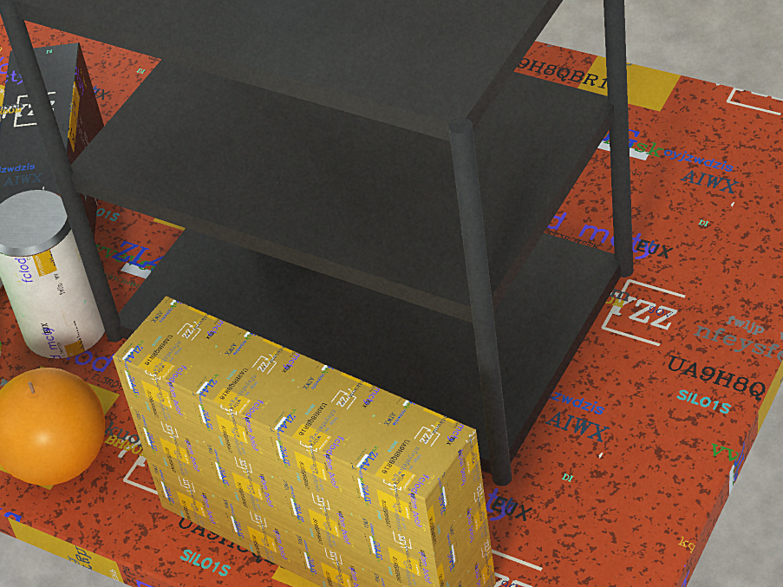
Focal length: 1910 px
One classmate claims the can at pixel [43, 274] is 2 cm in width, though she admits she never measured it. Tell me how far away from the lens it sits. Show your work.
Physical span: about 5.9 cm
Edges: (5, 288), (82, 263)
Apparent span = sqrt((82 - 5)^2 + (288 - 263)^2) = 81 px
Depth = focal length * physical span / apparent span = 1910 * 5.9 / 81 = 139.1 cm
